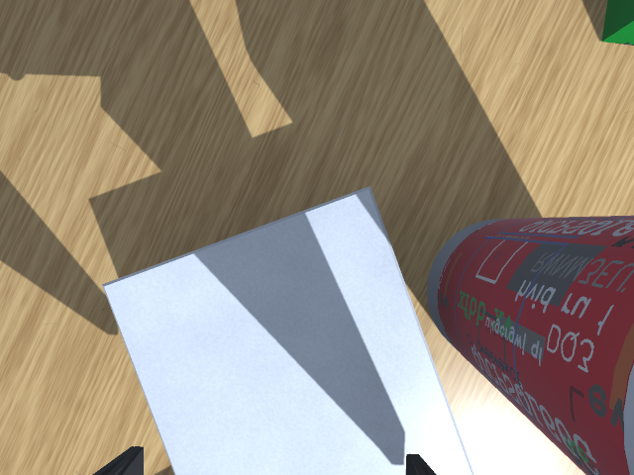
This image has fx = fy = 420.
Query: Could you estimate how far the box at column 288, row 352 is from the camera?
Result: 11.9cm
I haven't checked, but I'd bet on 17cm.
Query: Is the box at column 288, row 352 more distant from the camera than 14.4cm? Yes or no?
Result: no
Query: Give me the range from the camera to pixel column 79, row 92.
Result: 15.5cm
